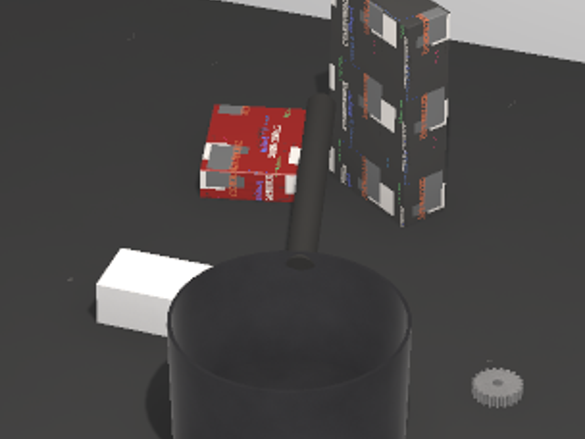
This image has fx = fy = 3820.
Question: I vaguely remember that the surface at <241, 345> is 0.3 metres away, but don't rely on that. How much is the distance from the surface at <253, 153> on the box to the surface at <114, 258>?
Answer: 0.19 metres

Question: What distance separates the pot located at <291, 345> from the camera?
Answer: 2.76 metres

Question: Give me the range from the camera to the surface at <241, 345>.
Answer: 2.75 metres

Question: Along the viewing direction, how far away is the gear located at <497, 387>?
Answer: 2.73 metres

